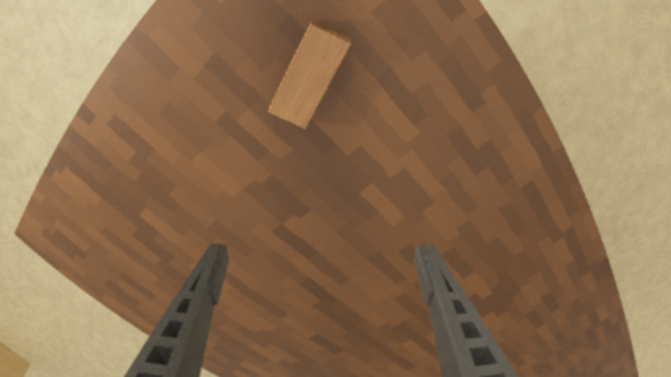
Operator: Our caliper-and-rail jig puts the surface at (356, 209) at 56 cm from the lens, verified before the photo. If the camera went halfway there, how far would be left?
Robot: 28 cm
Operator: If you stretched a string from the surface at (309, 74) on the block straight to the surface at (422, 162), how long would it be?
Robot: 20.1 cm
